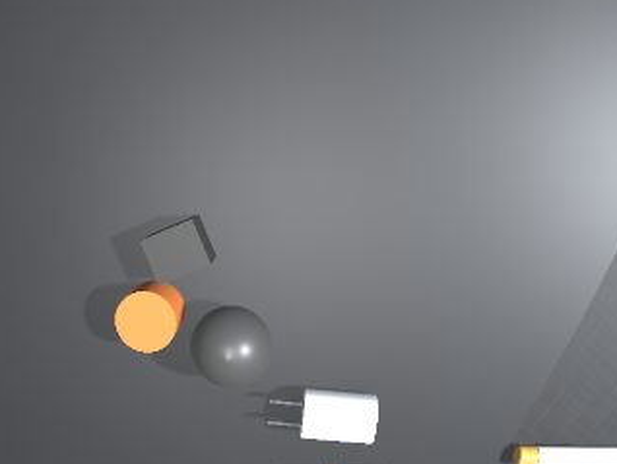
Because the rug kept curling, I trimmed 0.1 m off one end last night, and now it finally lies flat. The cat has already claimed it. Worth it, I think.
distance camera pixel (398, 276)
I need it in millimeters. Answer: About 334 millimetres
